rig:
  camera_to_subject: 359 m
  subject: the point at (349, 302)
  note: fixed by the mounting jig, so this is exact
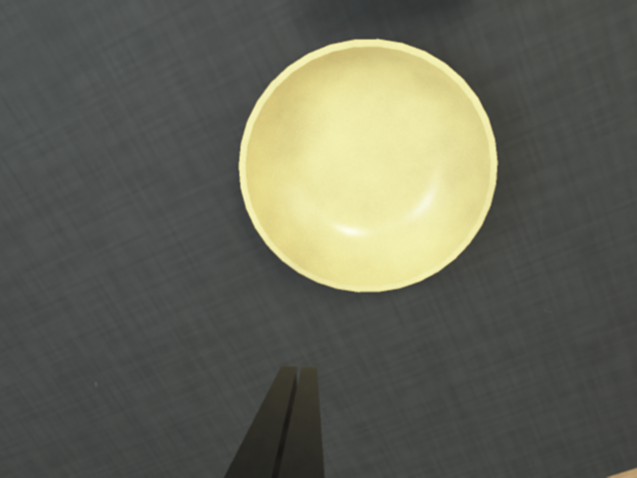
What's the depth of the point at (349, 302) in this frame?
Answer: About 359 millimeters, going by the photo. Is 359 m a typo?
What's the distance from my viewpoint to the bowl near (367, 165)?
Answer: approx. 325 millimeters
